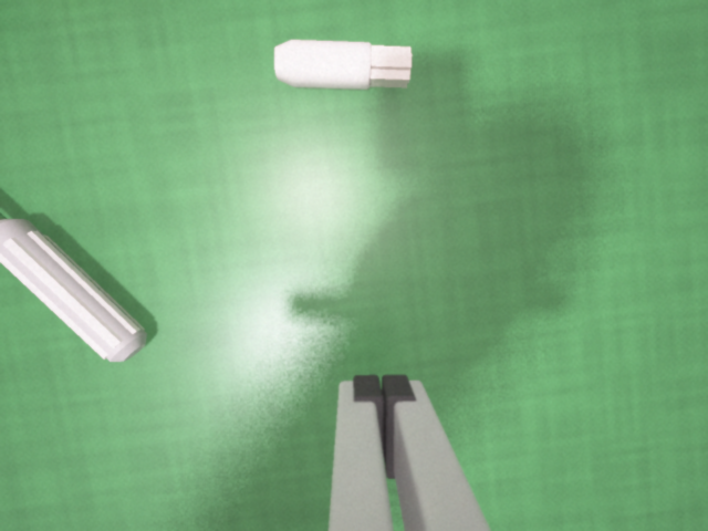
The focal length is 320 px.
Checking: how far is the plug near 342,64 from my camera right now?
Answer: Roughly 118 millimeters.
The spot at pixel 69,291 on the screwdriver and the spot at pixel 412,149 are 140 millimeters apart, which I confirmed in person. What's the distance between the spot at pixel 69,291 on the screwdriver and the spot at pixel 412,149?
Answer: 140 millimeters.
